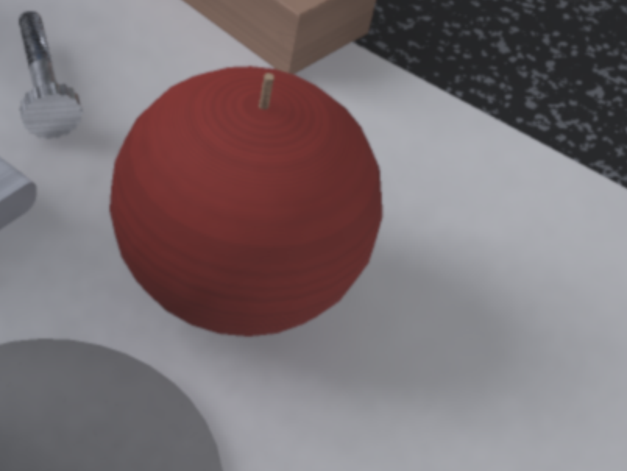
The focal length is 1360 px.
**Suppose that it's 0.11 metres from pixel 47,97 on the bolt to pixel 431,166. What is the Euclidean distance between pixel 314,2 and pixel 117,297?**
I get 0.112 metres.

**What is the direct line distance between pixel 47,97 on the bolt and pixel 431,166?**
It's 0.11 metres.

